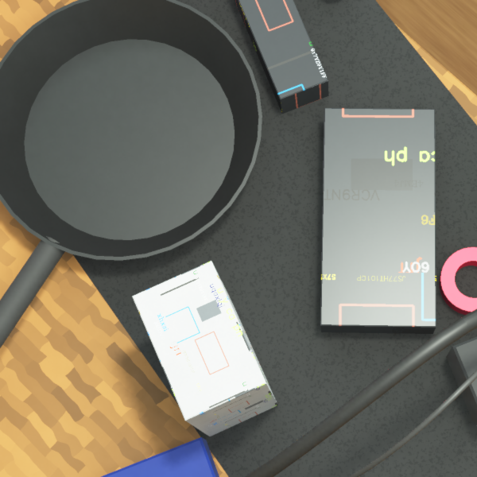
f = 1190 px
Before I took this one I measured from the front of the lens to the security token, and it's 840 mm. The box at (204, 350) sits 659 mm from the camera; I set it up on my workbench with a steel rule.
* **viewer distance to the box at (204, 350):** 659 mm
